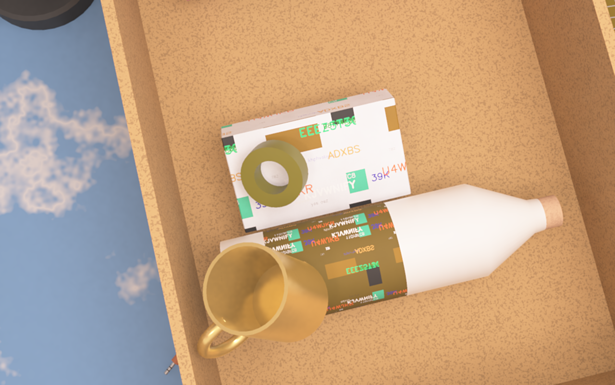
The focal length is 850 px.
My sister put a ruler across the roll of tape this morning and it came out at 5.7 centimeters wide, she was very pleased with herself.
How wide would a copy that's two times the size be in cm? 11.4
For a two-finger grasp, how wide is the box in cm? 10.2
